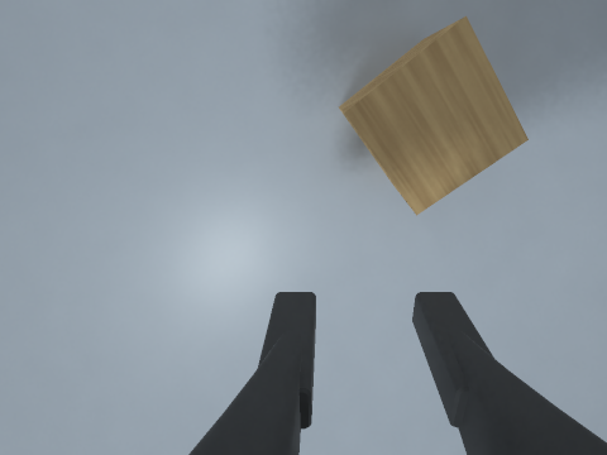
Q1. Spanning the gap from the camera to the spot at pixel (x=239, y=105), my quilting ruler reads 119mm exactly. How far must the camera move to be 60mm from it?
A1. 59mm

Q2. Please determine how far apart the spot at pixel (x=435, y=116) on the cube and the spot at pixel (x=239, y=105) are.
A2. 69mm

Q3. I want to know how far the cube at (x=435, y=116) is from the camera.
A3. 83mm

